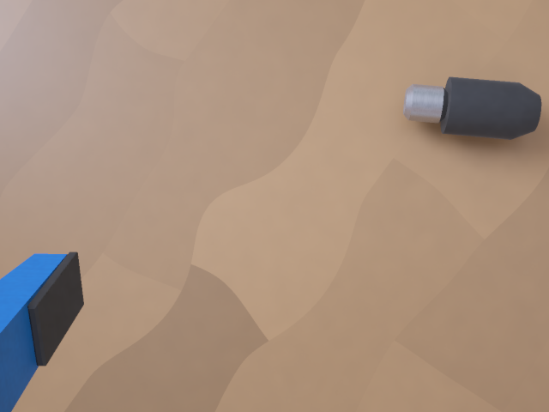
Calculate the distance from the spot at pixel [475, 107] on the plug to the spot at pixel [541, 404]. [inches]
About 4 inches apart.
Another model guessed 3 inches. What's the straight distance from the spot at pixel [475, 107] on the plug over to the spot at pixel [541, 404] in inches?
About 4 inches apart.
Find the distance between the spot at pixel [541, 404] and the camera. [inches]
Somewhere near 8 inches.
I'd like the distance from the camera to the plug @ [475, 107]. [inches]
Its depth is about 8 inches.
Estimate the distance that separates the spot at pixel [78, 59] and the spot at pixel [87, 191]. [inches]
It comes to 2 inches.
